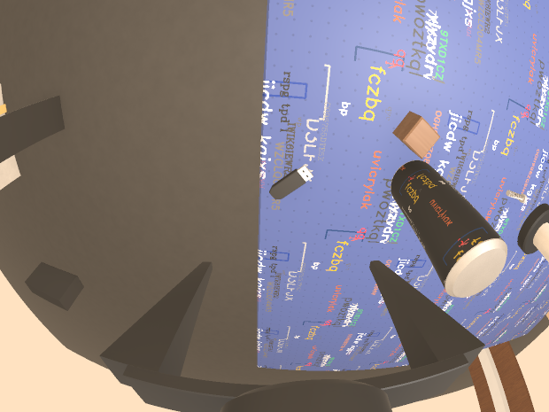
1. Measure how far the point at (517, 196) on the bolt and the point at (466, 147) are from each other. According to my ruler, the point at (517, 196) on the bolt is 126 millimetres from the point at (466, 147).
126 millimetres.
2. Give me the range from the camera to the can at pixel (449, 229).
~132 millimetres.
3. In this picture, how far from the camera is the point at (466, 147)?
~201 millimetres.
